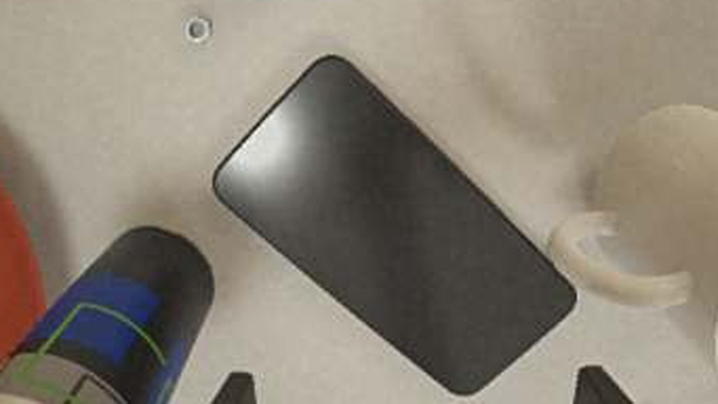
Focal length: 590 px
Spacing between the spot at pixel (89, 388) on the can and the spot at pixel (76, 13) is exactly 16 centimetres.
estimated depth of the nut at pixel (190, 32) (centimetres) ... 22.3
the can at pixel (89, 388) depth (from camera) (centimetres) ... 14.1
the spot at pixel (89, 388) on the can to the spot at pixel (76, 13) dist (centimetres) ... 16
